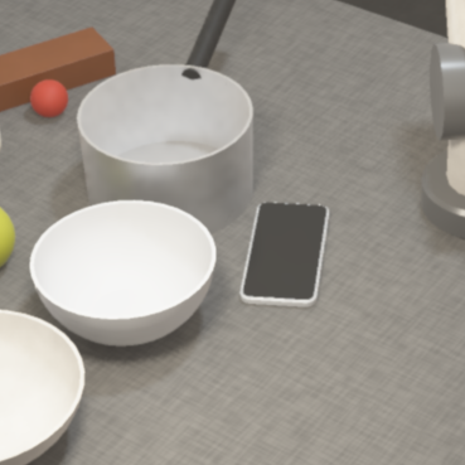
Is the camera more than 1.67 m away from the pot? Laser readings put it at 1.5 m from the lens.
no
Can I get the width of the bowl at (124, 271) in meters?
about 0.14 m
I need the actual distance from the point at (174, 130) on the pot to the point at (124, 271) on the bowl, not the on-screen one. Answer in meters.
about 0.18 m
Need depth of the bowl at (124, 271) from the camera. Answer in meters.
about 1.36 m
